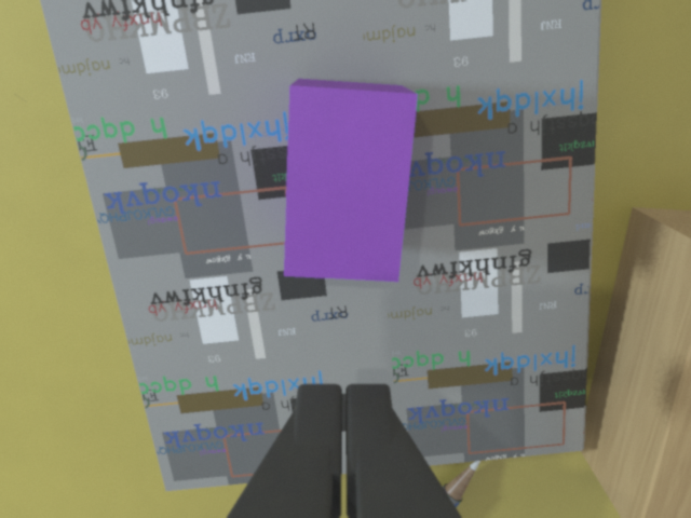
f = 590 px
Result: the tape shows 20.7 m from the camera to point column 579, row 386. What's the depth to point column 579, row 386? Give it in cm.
I think there's been a mix-up: it looks like 20.7 centimetres, not 20.7 m.
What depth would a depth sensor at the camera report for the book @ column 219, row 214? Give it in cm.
Maybe 18.4 centimetres.
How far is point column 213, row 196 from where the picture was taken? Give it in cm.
It's roughly 18.2 centimetres from the lens.
